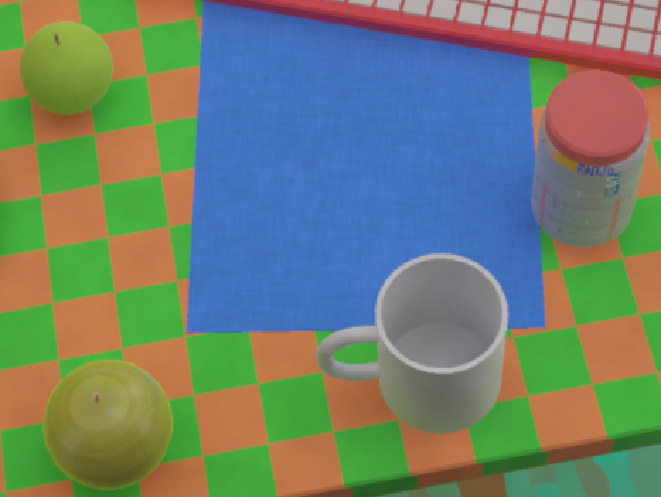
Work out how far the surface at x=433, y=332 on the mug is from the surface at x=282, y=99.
Around 202 mm.
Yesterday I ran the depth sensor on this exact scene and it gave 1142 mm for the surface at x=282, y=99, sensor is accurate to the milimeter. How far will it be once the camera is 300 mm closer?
842 mm.
